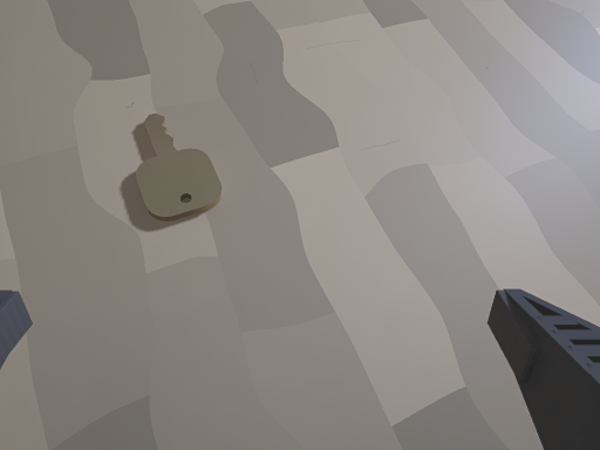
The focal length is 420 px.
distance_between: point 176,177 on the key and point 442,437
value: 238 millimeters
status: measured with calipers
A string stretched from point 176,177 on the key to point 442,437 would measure 238 millimeters.
